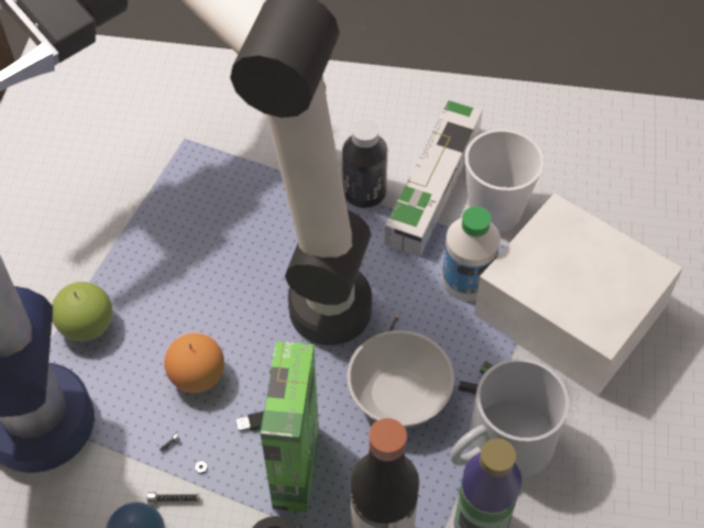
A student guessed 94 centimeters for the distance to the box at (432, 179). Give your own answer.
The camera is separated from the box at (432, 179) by 128.6 centimeters.
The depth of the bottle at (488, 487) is 97.5 centimeters.
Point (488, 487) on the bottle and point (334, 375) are 26.4 centimeters apart.
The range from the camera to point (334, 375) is 118.6 centimeters.
